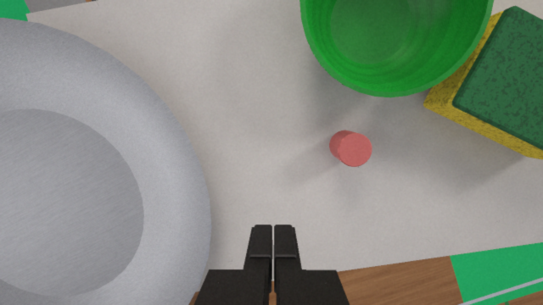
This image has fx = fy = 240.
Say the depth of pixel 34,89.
17.1 cm
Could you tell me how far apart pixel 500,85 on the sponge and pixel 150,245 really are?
25.9 cm
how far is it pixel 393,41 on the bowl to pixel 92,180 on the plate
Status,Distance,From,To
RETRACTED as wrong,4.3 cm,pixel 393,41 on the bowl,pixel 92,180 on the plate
24.1 cm
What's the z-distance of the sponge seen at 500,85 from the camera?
14.2 cm
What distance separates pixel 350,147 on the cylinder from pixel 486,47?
9.4 cm
